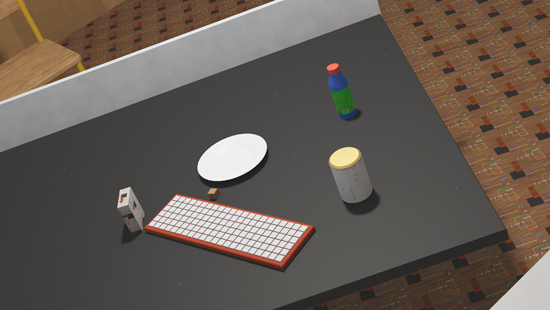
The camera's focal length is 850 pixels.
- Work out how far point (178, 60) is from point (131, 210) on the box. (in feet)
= 2.4
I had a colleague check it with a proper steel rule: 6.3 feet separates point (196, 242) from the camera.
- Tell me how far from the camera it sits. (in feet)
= 6.3
